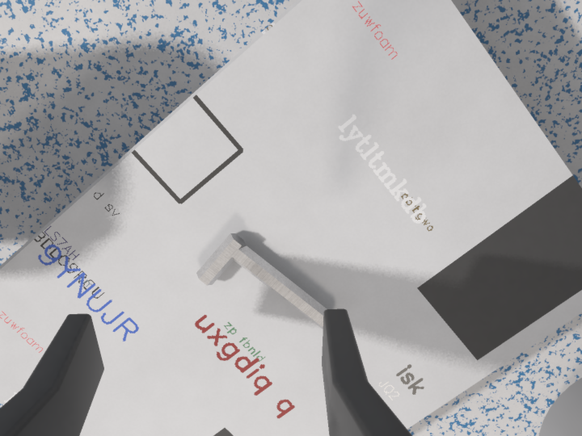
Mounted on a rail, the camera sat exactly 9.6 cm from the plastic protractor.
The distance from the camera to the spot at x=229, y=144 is 17 cm.
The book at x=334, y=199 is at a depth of 17.5 cm.
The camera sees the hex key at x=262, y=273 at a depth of 17.6 cm.
